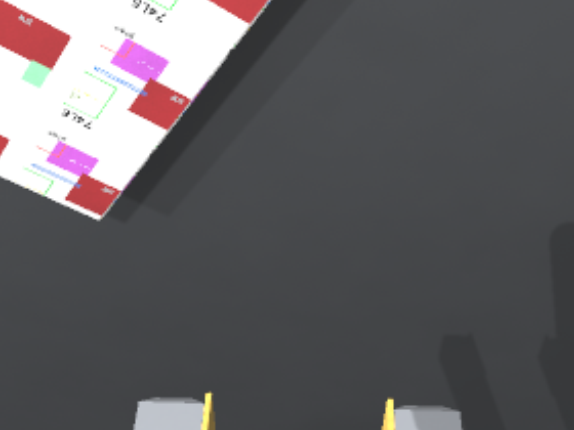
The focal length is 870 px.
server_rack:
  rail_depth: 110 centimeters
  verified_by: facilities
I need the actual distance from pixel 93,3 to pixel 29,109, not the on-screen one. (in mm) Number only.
51
